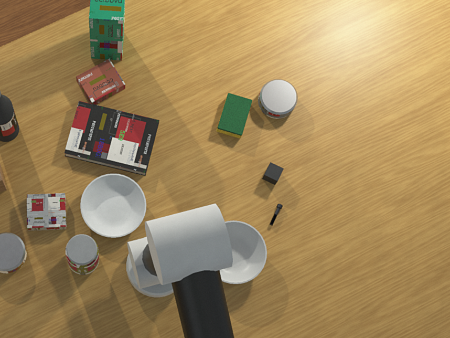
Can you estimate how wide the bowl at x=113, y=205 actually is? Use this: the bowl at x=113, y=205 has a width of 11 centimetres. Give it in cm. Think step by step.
Real size = 11.0 cm (from the question)
No estimate is needed, so the answer is 11.0 cm.
